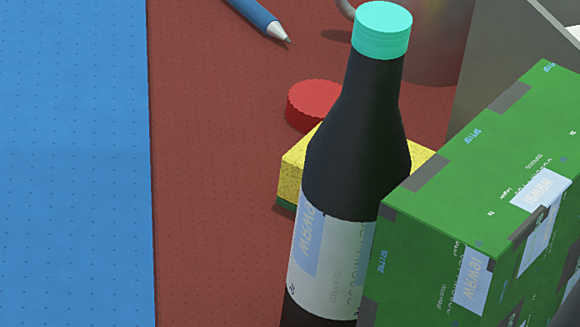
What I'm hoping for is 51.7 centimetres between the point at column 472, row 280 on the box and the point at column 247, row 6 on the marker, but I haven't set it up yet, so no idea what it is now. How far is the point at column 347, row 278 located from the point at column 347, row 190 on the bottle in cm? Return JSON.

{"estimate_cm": 6.4}

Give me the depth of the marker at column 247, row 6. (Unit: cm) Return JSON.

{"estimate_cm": 122.8}

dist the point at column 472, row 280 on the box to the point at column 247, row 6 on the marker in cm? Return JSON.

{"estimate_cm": 55.1}

